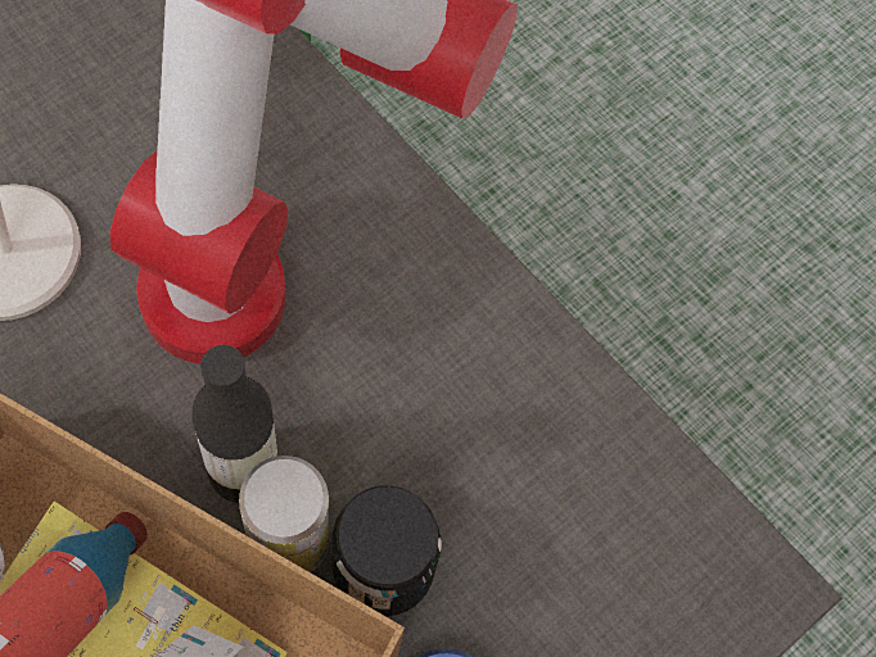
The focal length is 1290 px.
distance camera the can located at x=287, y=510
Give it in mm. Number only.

945

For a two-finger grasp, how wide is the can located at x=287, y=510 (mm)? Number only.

63

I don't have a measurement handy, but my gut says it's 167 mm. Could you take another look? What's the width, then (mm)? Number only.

63

